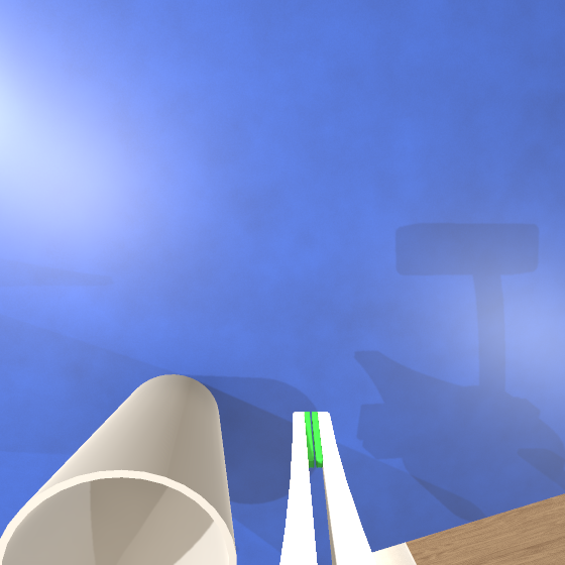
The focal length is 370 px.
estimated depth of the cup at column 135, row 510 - 8 inches.
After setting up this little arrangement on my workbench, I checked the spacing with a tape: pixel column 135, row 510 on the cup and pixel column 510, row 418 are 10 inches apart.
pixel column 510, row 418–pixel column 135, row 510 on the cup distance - 10 inches.
